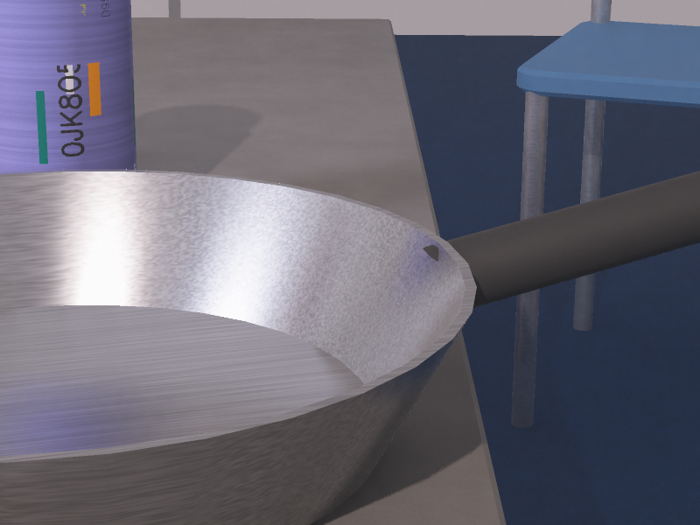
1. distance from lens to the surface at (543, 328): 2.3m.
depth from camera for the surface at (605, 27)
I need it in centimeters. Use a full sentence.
The distance between the lens and the surface at (605, 27) is 211.8cm.
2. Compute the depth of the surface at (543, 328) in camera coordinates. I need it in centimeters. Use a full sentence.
Seen from the camera, the surface at (543, 328) lies at a depth of 230cm.
